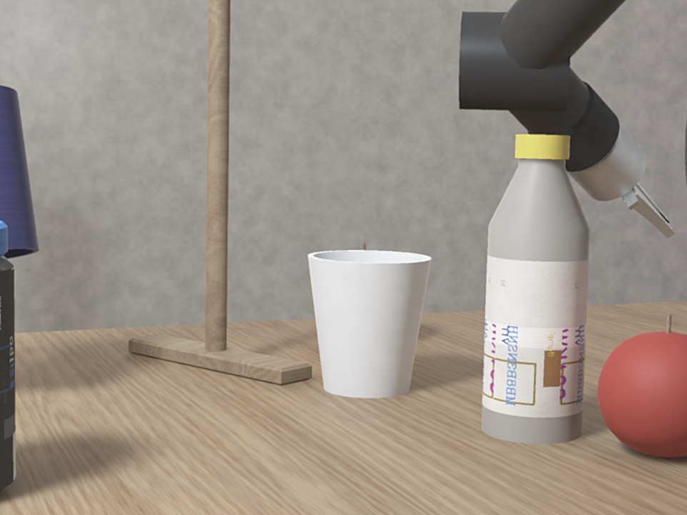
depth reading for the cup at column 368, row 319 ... 713 mm
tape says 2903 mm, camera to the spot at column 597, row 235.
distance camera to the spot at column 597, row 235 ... 2903 mm
